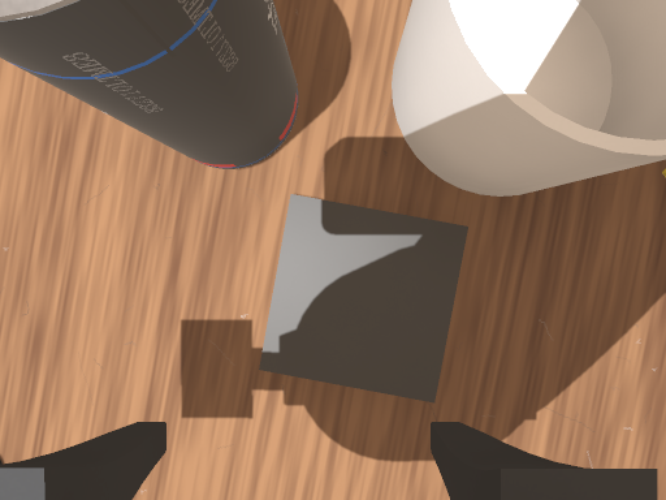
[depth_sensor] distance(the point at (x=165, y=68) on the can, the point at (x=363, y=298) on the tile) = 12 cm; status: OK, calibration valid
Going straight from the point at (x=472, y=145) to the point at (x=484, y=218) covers 6 cm.
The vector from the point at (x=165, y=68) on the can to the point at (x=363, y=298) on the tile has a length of 12 cm.
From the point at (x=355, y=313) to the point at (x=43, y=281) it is 13 cm.
